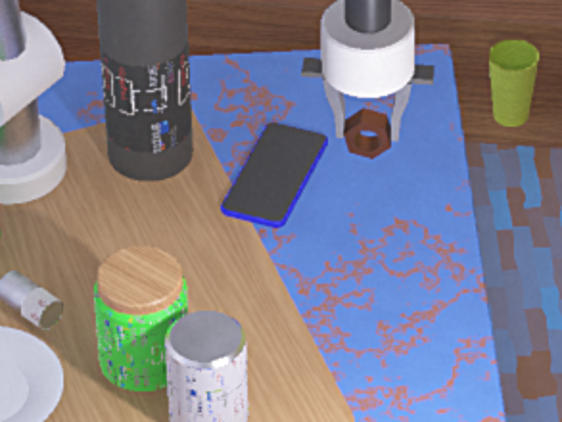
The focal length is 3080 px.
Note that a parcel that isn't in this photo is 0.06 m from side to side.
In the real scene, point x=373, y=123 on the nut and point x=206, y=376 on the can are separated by 0.28 m, point to point.
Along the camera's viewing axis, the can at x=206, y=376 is 2.81 m out.
